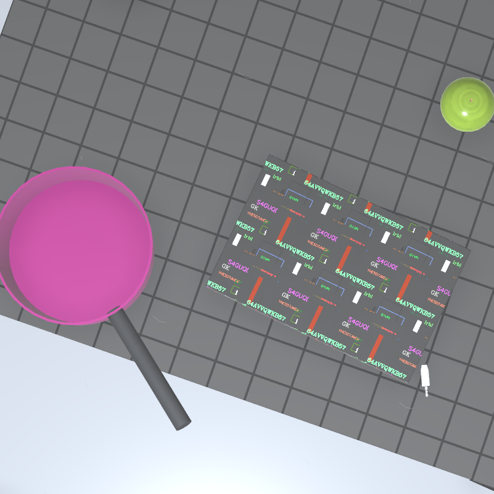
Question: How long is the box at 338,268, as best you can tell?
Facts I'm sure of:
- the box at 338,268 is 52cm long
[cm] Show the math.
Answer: Physical size = 52.0 cm (your figure)
So the length is 52.0 cm.
